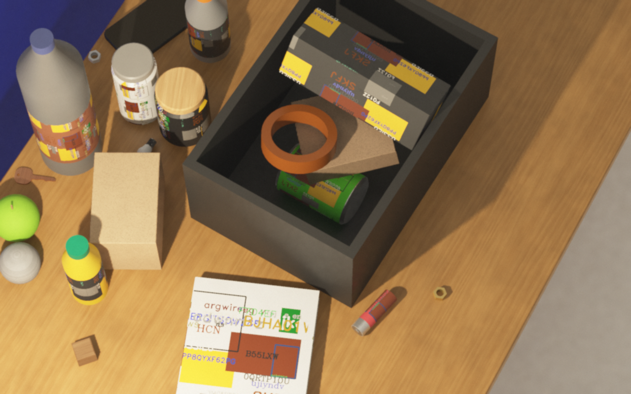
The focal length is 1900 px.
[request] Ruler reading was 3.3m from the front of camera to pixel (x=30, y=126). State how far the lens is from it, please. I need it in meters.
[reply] 3.3m.
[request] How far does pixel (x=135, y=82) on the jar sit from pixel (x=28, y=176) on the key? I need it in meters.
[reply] ~0.2m.
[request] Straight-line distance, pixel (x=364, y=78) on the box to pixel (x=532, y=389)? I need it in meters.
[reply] ~0.9m.
